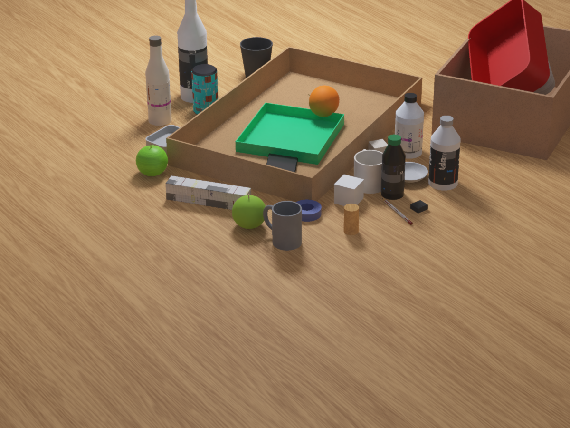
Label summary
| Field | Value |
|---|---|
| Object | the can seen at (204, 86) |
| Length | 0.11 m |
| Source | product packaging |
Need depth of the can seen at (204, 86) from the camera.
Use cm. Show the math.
True size = 11.0 cm (your figure)
Endpoints: (204, 64), (206, 107)
Size in the image = √((206 − 204)² + (107 − 64)²) = 43 px
Focal length ≈ 1400 px
Distance = focal length × true size / size in the image = 1400 × 11.0 / 43 = 358.1 cm
